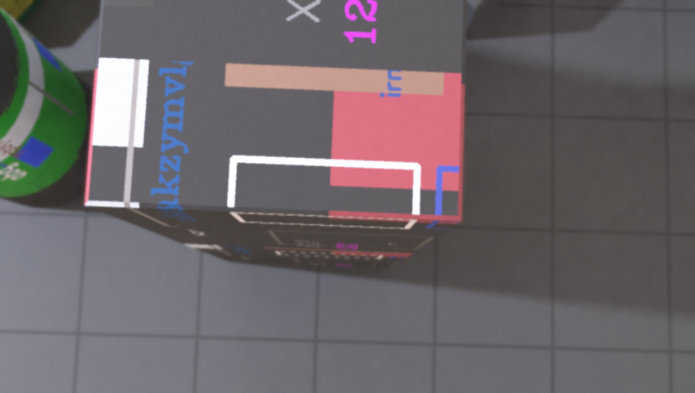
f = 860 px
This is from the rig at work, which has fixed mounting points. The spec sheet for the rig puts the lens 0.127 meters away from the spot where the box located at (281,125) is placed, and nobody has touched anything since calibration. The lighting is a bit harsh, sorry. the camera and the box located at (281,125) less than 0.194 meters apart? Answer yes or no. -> yes
